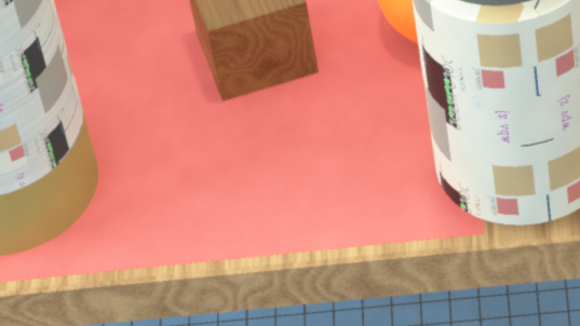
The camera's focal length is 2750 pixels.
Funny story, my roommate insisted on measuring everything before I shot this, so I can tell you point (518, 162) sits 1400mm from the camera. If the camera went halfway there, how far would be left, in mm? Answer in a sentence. It works out to 700mm.
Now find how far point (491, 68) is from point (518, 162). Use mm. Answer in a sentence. I get 69mm.
